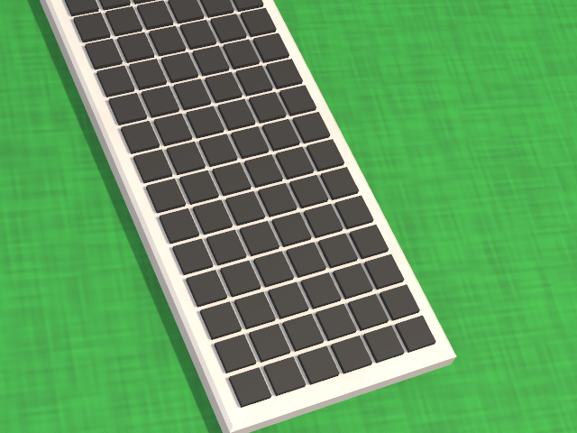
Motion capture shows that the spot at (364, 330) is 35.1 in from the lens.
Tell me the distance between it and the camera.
35.1 in.
